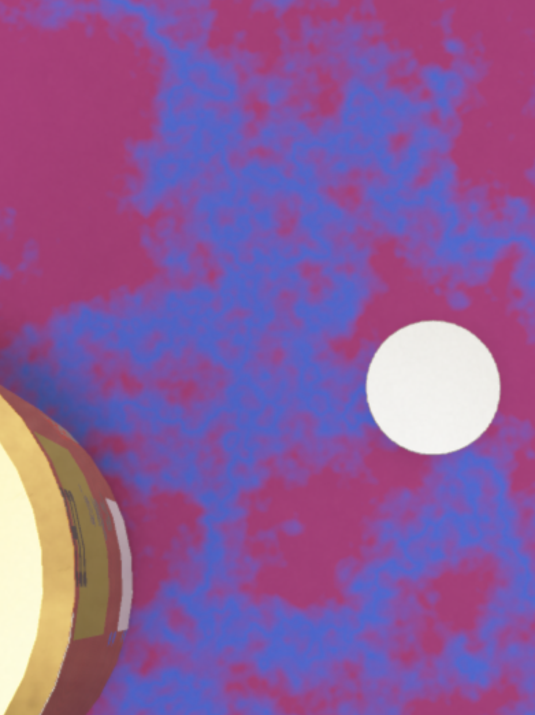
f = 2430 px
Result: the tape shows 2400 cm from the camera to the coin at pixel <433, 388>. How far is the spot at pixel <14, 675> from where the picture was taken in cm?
about 33.3 cm
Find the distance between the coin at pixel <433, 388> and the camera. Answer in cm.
It looks closer to 44.3 cm, so I'd double-check that 2400 cm.
